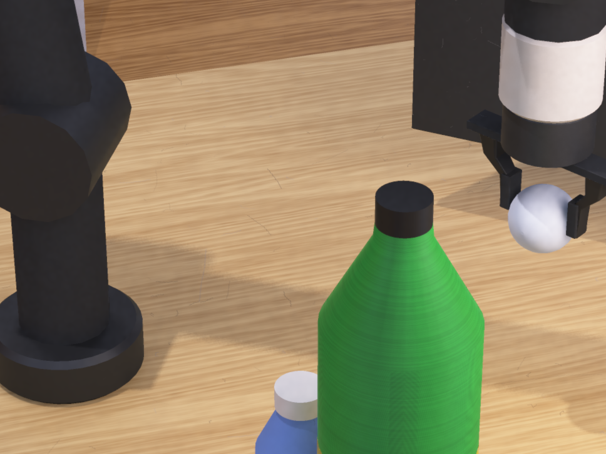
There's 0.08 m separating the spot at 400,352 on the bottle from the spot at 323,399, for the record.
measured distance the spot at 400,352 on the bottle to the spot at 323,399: 0.08 m.
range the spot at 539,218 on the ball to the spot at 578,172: 0.05 m.
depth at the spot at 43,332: 1.96 m.
